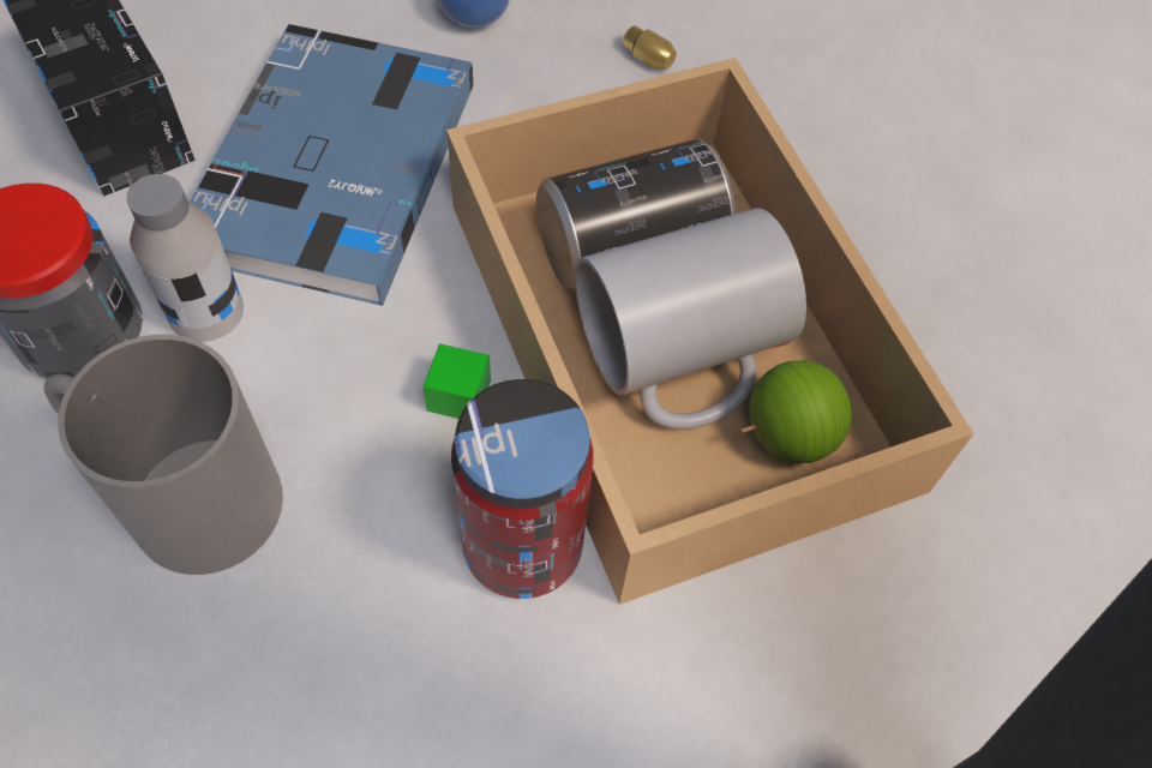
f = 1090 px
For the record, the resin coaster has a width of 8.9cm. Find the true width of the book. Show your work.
Distance from the camera ≈ 73.8 cm
Opposite edges: (235, 118), (426, 197)
Apparent size = sqrt((426 - 235)^2 + (197 - 118)^2) = 207 px
True size = distance from the camera * apparent size / focal length = 73.8 * 207 / 1090 = 14.0 cm
